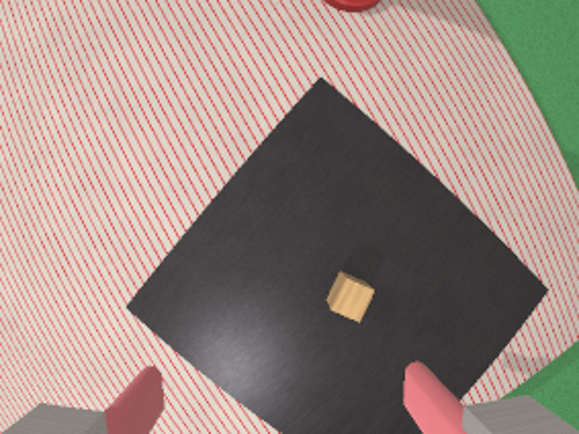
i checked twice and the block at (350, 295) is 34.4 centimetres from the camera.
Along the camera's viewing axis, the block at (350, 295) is 34.4 centimetres out.
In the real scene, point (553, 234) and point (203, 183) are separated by 34.6 centimetres, point to point.
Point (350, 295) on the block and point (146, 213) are 19.5 centimetres apart.
